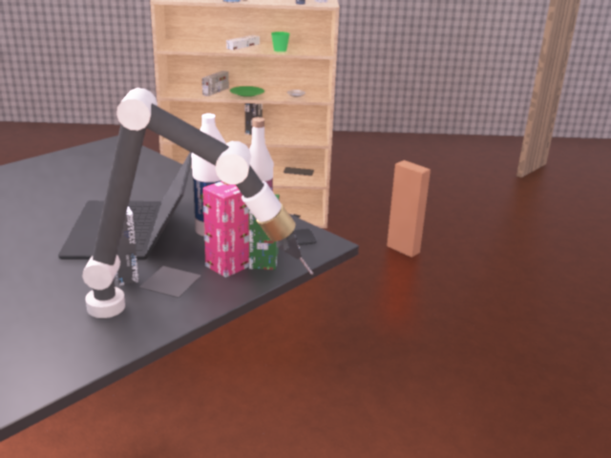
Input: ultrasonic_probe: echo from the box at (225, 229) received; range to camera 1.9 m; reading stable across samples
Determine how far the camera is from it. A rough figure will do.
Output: 1.9 m
